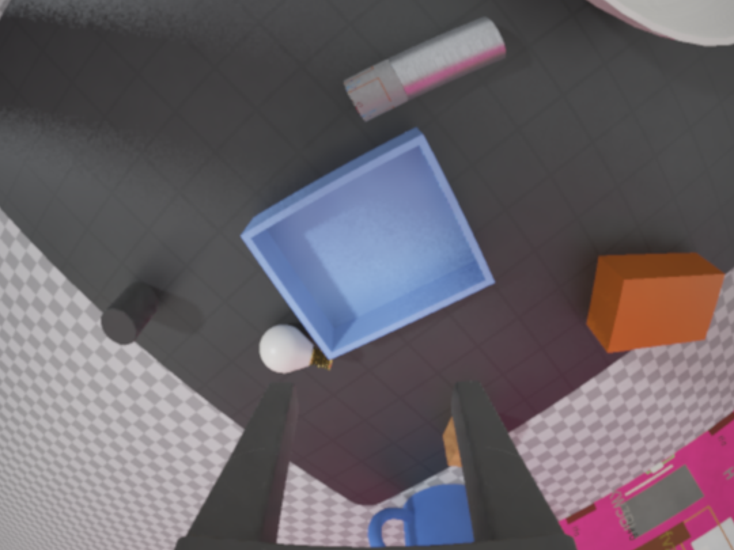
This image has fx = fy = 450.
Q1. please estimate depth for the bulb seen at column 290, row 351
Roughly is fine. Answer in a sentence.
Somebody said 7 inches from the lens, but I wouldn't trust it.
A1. The distance between the lens and the bulb seen at column 290, row 351 is 9 inches.

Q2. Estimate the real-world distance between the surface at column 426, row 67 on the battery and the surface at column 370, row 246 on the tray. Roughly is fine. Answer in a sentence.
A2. Measured point to point, the surface at column 426, row 67 on the battery and the surface at column 370, row 246 on the tray are 4 inches apart.

